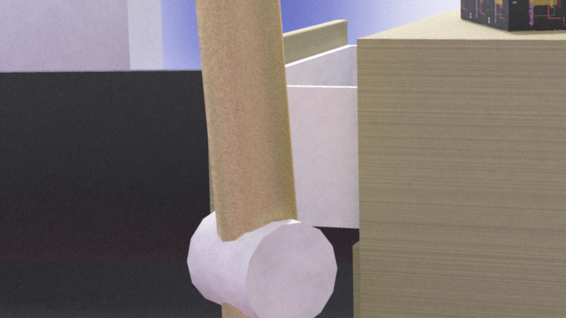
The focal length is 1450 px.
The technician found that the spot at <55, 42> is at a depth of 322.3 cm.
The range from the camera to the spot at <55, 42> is 322.3 cm.
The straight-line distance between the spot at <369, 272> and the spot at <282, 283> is 11 cm.
